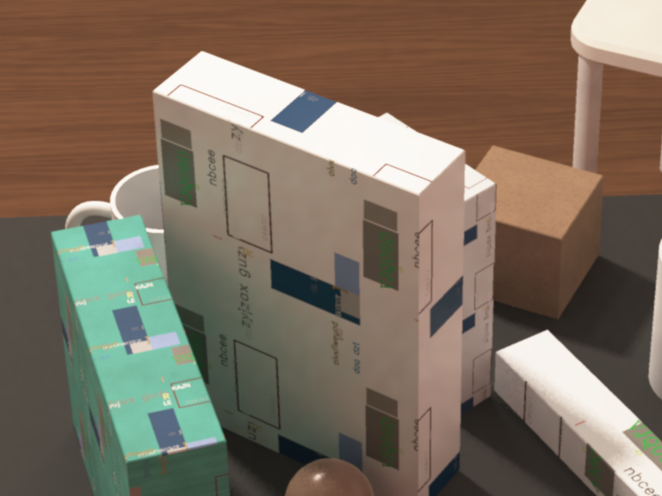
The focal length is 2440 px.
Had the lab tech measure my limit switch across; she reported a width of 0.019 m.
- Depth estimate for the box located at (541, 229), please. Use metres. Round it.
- 1.7 m
